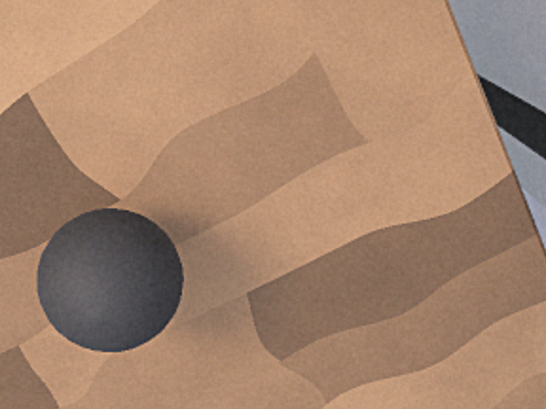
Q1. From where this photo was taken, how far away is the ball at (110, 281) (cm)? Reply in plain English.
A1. The scene depth at the ball at (110, 281) is 24.2 centimeters.

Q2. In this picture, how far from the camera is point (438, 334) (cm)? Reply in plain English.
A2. The depth of point (438, 334) is 33.7 centimeters.

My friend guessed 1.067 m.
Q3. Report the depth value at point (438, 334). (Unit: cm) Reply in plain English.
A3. The scene depth at point (438, 334) is 33.7 centimeters.

